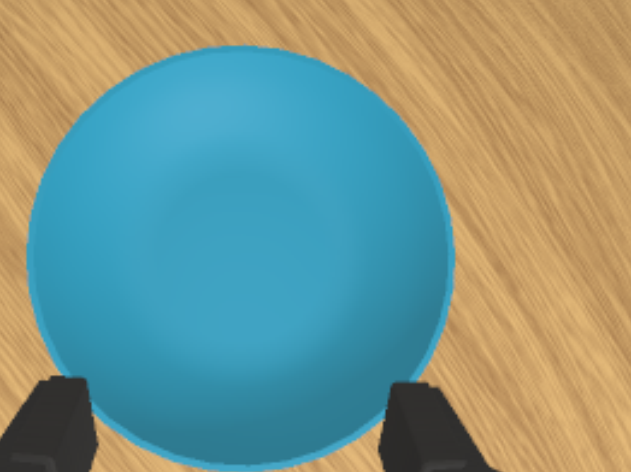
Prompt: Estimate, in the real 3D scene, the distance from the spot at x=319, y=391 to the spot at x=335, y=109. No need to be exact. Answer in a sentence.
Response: It's about 11 cm.

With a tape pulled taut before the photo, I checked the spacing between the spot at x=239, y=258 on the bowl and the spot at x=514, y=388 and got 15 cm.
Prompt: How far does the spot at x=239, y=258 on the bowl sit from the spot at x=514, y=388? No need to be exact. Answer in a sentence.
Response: I get 15 cm.

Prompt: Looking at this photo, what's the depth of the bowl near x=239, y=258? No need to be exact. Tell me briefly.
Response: 22 cm from the camera.

